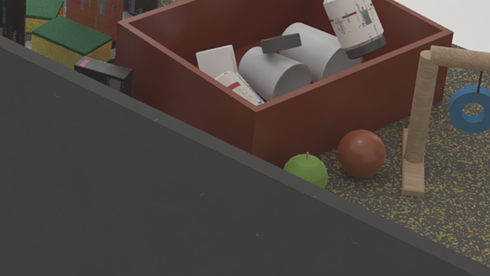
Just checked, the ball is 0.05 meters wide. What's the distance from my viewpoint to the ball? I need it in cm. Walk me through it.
Actual size ≈ 5.0 cm (your figure)
Opposite edges: (337, 153), (385, 153)
Size in the image = 385 − 337 = 48 px
Focal length ≈ 1540 px
Depth = focal length × actual size ÷ size in the image = 1540 × 5.0 ÷ 48 = 160.4 cm
